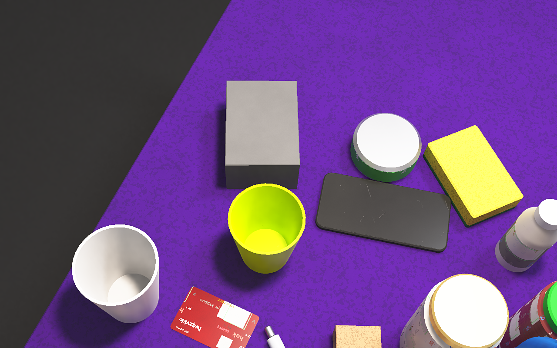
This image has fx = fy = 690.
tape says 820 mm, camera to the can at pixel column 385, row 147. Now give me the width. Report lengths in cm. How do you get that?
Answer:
Distance from the camera ~ 82.0 cm (your figure)
Endpoints: (353, 137), (418, 157)
Apparent size = sqrt((418 - 353)**2 + (157 - 137)**2) = 68 px
Real size = distance from the camera * apparent size / focal length = 82.0 * 68 / 690 = 8.1 cm
